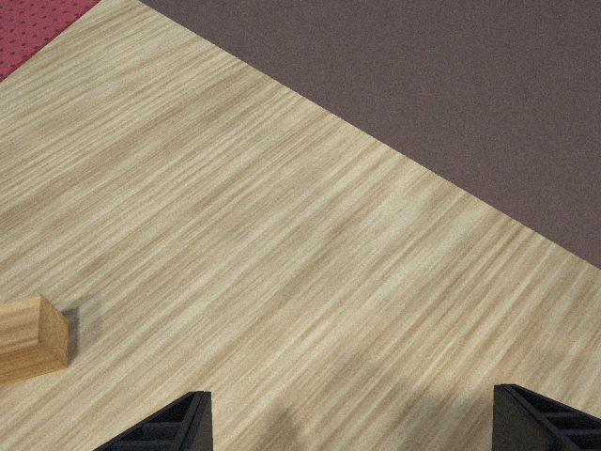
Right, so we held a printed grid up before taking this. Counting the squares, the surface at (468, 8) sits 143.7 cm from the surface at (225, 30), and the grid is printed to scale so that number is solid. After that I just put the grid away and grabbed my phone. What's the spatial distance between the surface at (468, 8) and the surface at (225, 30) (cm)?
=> 143.7 cm
